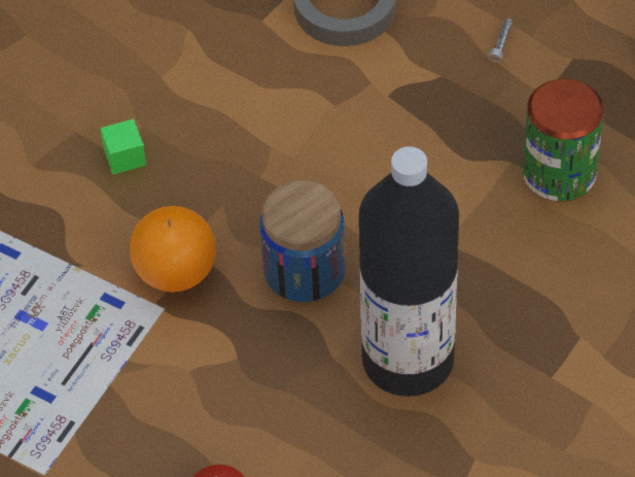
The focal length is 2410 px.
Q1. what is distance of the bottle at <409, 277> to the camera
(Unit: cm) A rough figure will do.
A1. about 211 centimeters

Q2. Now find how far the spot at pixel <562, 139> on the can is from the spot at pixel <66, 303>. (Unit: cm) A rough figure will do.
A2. about 50 centimeters

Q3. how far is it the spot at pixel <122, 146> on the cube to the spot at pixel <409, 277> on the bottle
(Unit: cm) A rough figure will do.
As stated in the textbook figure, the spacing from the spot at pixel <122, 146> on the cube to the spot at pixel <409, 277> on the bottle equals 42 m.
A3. Roughly 42 centimeters. The 42 m figure must have the wrong number or unit.

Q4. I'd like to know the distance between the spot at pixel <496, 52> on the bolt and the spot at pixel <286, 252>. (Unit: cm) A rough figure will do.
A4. about 37 centimeters

